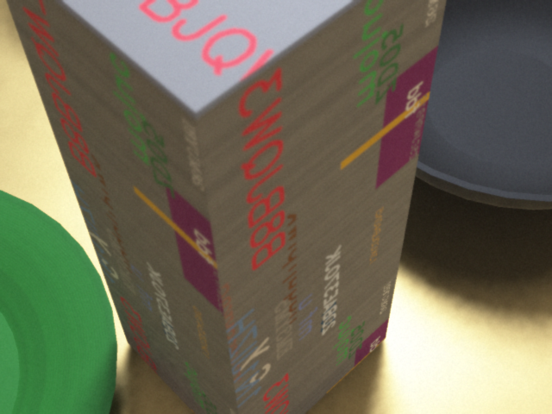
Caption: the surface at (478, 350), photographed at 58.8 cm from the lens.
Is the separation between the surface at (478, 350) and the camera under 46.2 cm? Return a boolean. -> False
